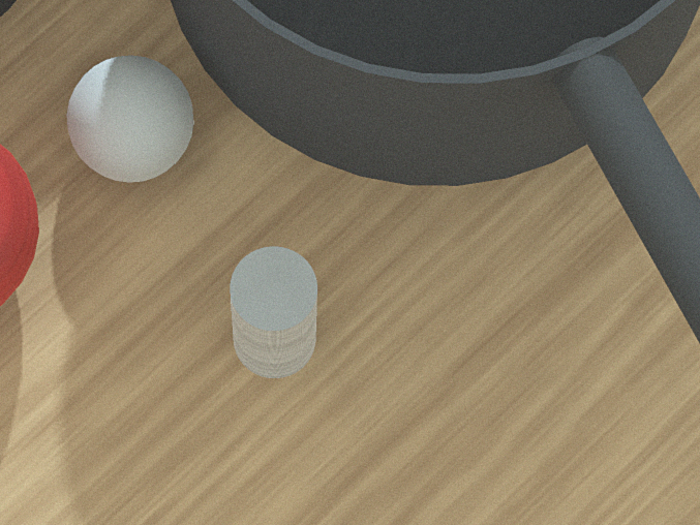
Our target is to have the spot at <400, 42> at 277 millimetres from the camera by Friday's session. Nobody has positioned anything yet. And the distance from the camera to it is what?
Close to 1061 millimetres.
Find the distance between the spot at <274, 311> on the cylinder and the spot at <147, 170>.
Estimated: 82 millimetres.
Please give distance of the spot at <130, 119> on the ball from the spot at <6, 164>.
Close to 45 millimetres.
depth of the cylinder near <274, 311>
Depth: 973 millimetres.
